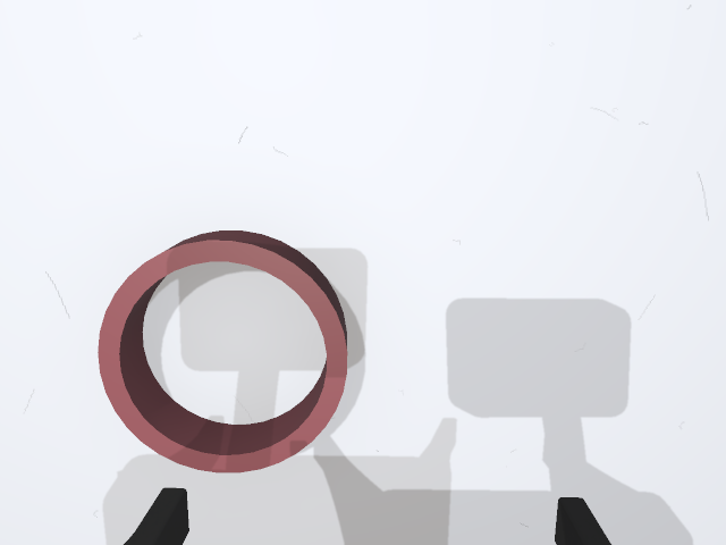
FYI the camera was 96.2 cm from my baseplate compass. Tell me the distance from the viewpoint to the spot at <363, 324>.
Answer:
22.6 cm
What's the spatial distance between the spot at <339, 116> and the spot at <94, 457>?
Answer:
17.7 cm
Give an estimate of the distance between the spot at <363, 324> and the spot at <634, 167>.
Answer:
12.4 cm
